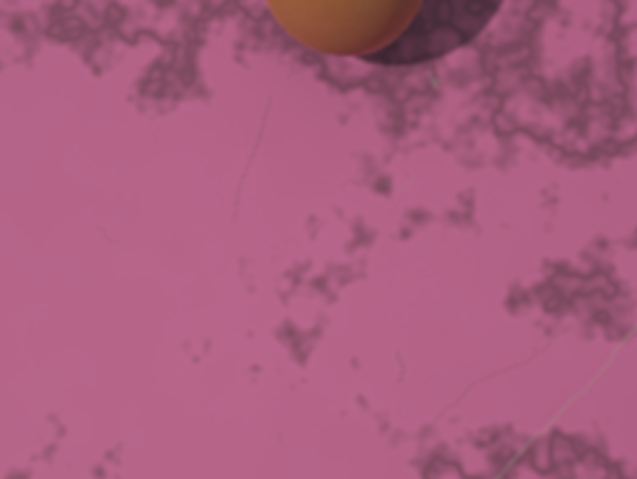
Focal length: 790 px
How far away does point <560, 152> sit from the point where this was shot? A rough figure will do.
0.13m.
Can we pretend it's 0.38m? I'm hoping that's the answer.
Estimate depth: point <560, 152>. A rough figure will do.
0.13m.
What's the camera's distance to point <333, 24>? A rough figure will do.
0.12m.
